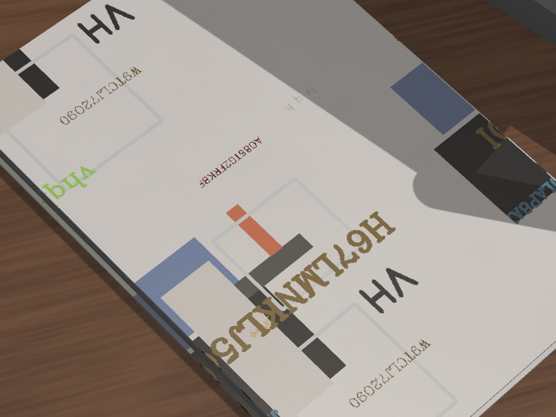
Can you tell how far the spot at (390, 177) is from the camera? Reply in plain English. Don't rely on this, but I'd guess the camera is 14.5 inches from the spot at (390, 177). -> The scene depth at the spot at (390, 177) is 23.5 inches.
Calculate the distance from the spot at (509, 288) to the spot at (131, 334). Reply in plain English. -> The distance from the spot at (509, 288) to the spot at (131, 334) is 4.3 inches.
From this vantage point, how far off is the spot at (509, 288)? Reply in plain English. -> Along the camera's viewing axis, the spot at (509, 288) is 22.9 inches out.
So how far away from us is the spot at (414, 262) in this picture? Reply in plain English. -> The camera sees the spot at (414, 262) at a depth of 23 inches.
